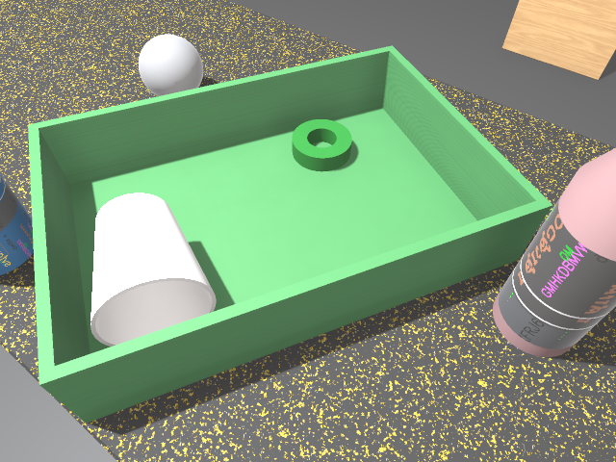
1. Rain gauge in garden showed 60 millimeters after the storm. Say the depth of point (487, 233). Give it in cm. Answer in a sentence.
It's 35.2 centimetres away.
